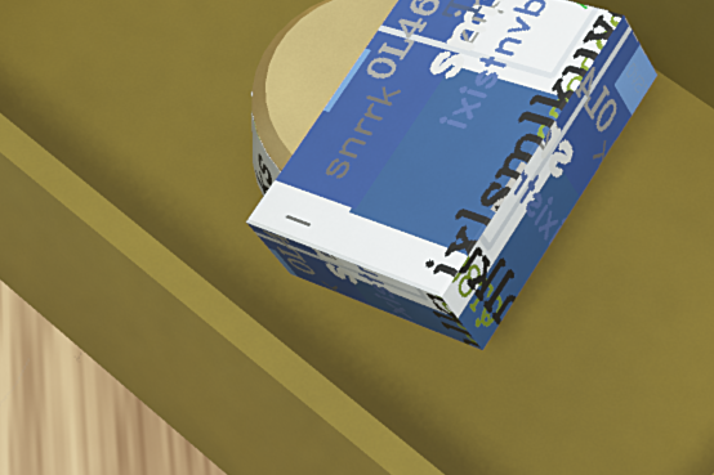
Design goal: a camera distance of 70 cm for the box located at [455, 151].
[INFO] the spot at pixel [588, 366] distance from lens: 60 cm
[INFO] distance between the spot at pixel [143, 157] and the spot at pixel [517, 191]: 15 cm
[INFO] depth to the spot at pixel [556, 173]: 54 cm
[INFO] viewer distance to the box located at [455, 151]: 54 cm
